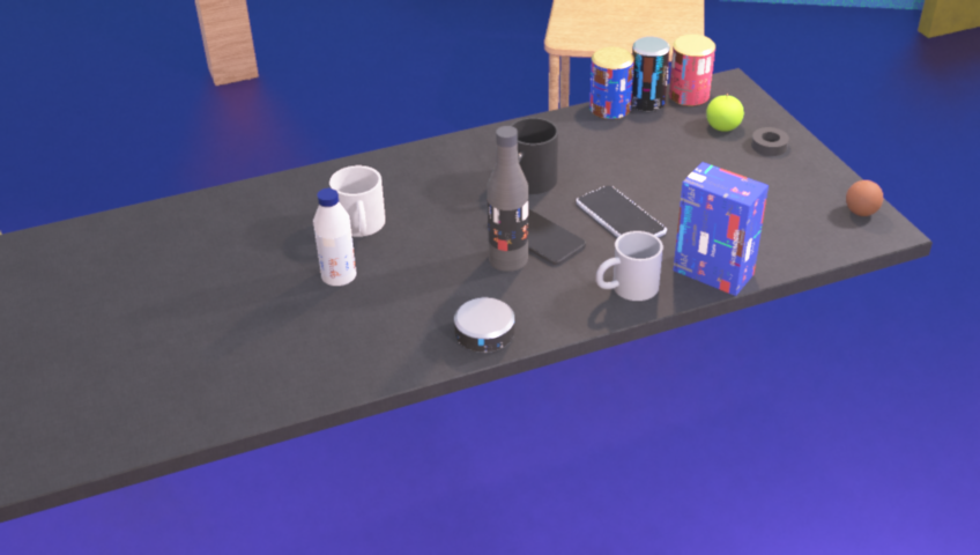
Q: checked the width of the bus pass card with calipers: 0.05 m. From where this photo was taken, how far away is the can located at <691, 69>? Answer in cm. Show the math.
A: Physical size: about 7.0 cm
Endpoints: (672, 68), (711, 72)
Apparent size = sqrt((711 - 672)^2 + (72 - 68)^2) = 39 px
Focal length: about 1160 px
Distance from the camera = focal length * physical size / apparent size = 1160 * 7.0 / 39 = 208.2 cm
